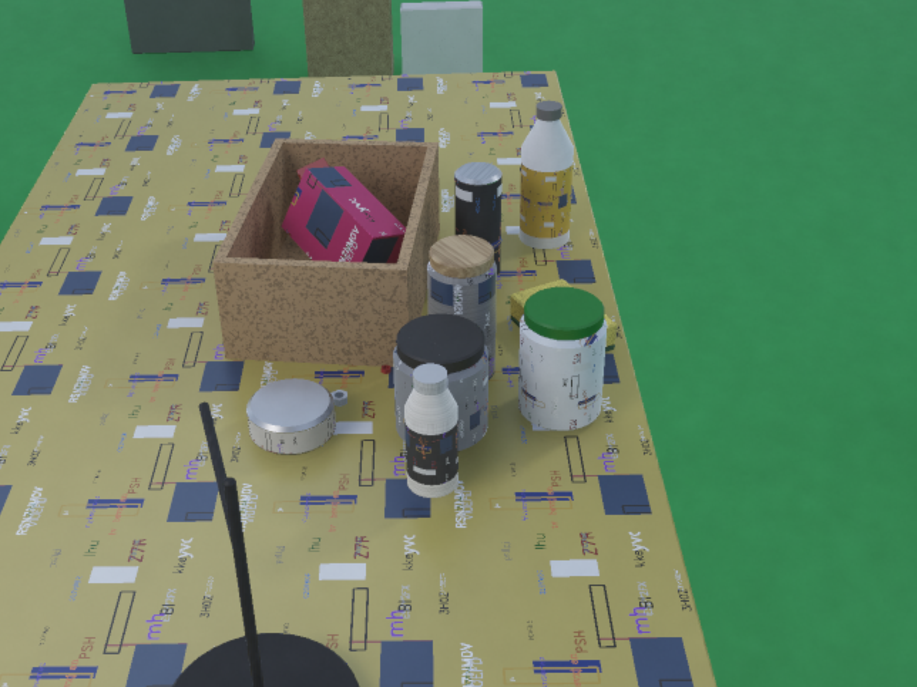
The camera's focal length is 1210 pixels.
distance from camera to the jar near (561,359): 112.4 centimetres
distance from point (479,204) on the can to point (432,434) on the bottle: 37.4 centimetres
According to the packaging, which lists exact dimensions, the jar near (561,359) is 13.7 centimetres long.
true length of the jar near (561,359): 13.7 centimetres
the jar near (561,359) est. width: 7.9 centimetres
